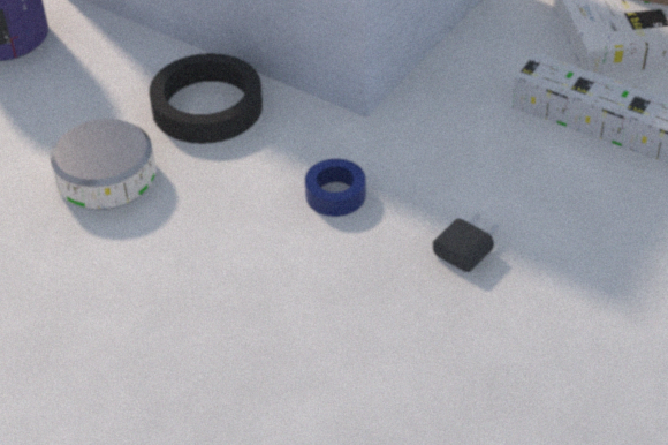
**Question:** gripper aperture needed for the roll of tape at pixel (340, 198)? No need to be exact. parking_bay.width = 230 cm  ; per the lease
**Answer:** 5 cm

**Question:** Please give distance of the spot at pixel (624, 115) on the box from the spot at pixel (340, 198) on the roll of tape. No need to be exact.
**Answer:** 26 cm

